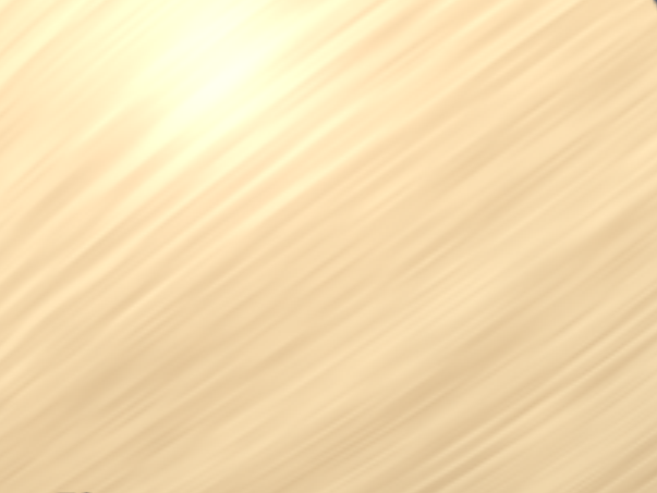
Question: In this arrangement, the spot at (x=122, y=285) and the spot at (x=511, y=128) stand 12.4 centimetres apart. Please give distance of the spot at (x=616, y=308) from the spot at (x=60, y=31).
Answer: As the crow flies, the spot at (x=616, y=308) to the spot at (x=60, y=31) is 19 centimetres.

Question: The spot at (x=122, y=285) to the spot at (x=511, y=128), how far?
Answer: The direct distance between the spot at (x=122, y=285) and the spot at (x=511, y=128) works out to 12.4 centimetres.

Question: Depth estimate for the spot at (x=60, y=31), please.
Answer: The spot at (x=60, y=31) sits 18.4 centimetres from the camera.

